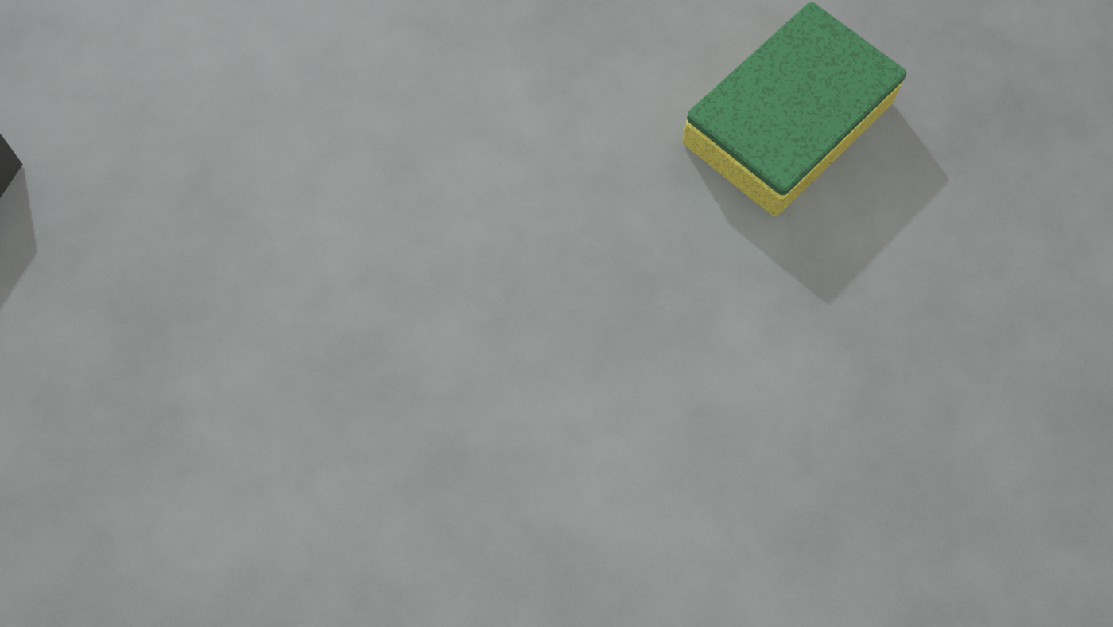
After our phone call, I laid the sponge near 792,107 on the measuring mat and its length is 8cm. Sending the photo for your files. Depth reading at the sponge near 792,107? 47cm.
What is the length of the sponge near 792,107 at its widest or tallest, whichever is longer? 8cm.
